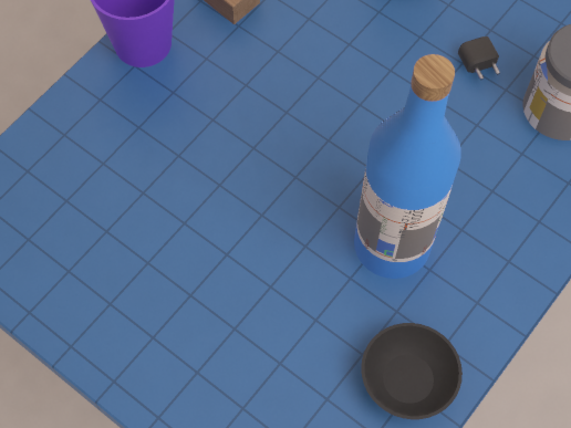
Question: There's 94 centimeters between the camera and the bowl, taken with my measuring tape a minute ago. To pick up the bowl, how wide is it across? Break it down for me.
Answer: Distance from the camera = 94.0 cm (given)
Edges: (375, 335), (447, 406)
Size in the image = √((447 - 375)² + (406 - 335)²) = 101 px
Focal length ≈ 1030 px
Real size = distance from the camera × size in the image / focal length = 94.0 × 101 / 1030 = 9.2 cm
